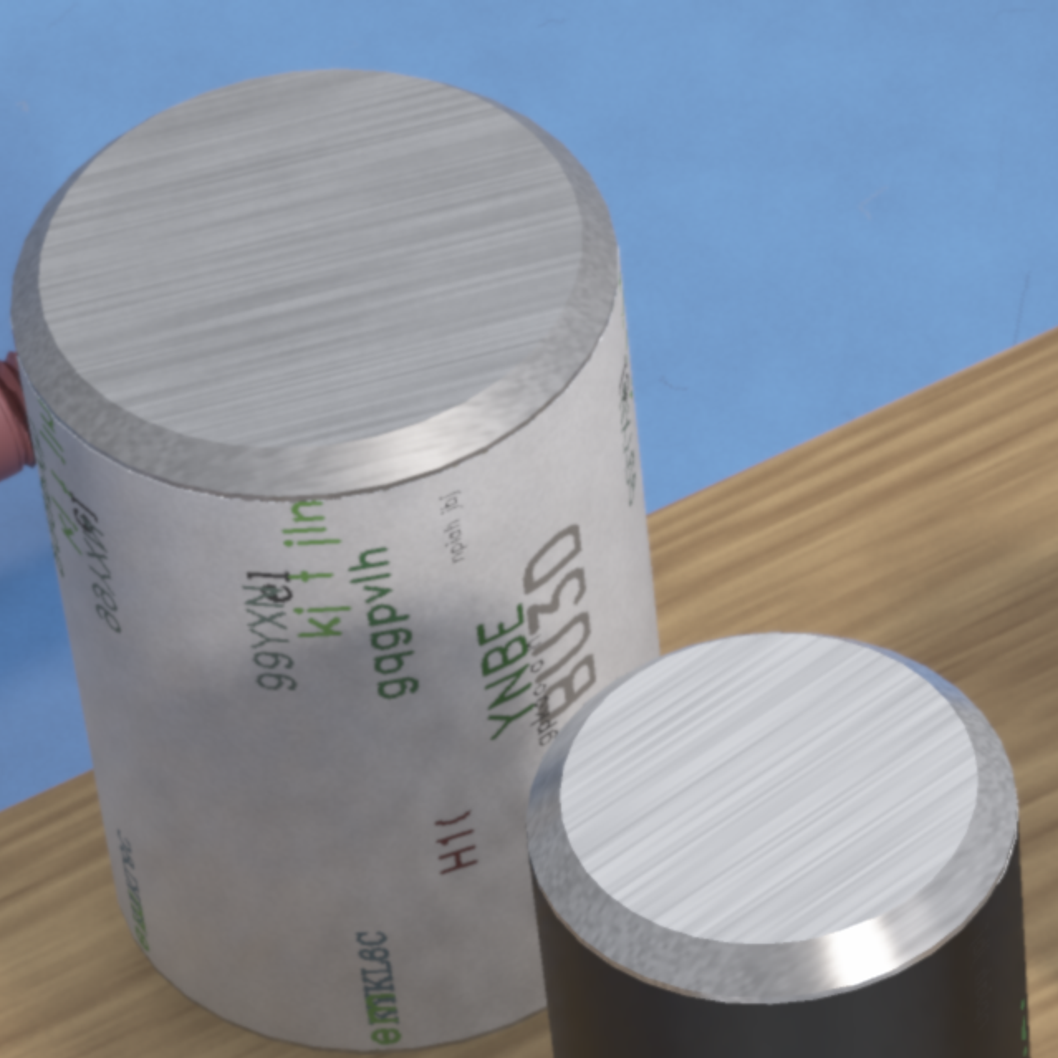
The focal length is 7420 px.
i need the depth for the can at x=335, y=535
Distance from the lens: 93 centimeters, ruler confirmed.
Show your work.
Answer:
Depth ≈ 93.0 cm (given)
So the depth is 93.0 cm.
